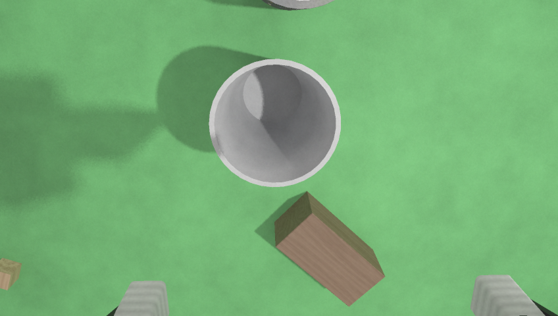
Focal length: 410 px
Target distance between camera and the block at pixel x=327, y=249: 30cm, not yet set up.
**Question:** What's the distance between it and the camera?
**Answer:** 33.8cm

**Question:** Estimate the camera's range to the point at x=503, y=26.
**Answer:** 32.5cm

